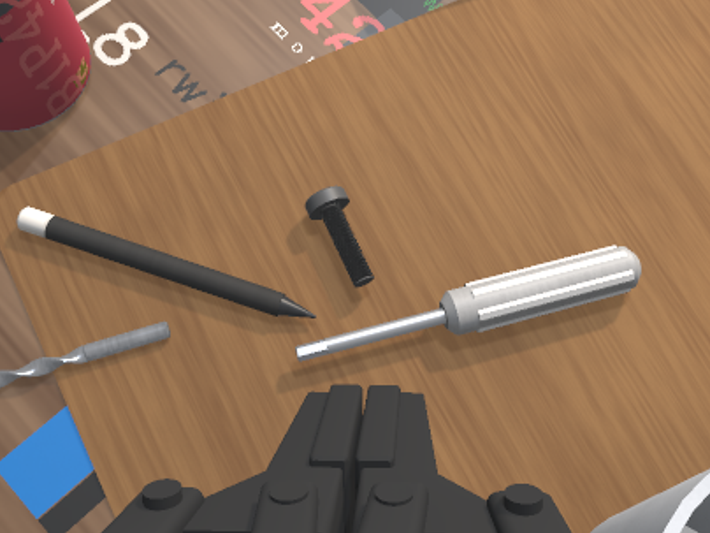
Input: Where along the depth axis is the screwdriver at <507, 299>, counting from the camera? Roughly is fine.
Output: Its depth is about 10 inches.
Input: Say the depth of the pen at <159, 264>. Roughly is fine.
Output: Roughly 11 inches from the viewpoint.
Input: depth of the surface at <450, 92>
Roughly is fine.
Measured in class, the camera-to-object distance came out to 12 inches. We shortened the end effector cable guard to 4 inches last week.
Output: It's 12 inches away.
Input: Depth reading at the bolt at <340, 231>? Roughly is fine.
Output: The camera is 11 inches from the bolt at <340, 231>.
